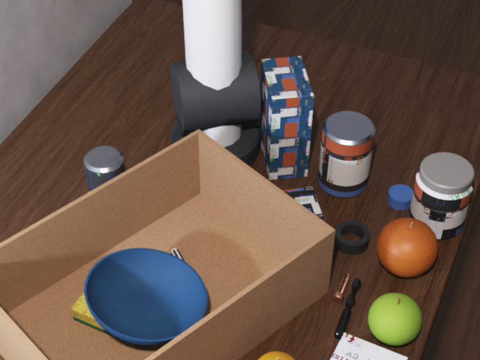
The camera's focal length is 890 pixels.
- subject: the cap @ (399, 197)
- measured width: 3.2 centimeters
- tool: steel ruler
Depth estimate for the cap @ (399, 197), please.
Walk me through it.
True size = 3.2 cm (from the question)
Edges: (388, 194), (410, 199)
Apparent size = √((410 − 388)² + (199 − 194)²) = 23 px
Depth = focal length × true size / apparent size = 890 × 3.2 / 23 = 123.8 cm
